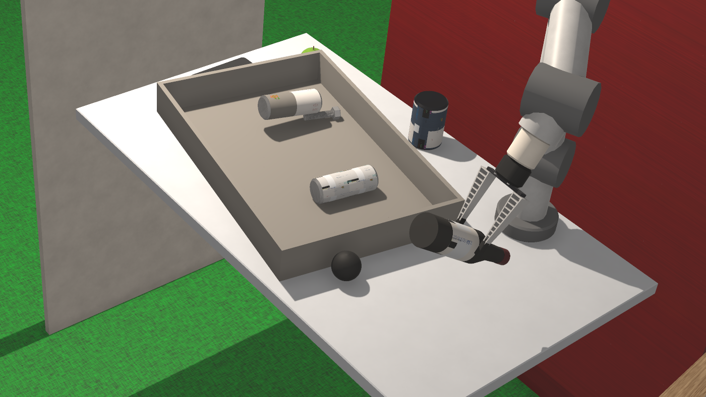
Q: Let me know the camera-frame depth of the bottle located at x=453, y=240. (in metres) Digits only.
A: 2
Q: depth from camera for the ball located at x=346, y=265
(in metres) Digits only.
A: 2.23
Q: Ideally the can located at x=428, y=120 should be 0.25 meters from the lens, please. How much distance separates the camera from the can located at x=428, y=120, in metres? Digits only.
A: 2.57
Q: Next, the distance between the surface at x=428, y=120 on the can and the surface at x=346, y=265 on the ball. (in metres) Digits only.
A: 0.48
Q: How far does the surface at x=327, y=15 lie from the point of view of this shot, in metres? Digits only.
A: 4.72
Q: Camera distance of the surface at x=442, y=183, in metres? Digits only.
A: 2.41
